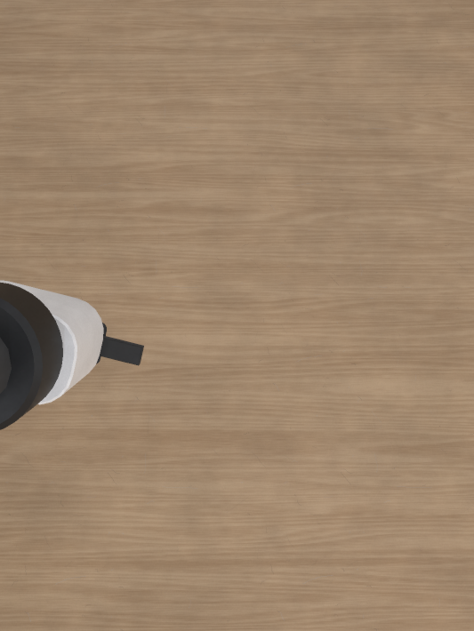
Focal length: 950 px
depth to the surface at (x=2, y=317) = 43.5 cm.
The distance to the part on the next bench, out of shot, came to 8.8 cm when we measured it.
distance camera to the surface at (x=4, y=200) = 83 cm.
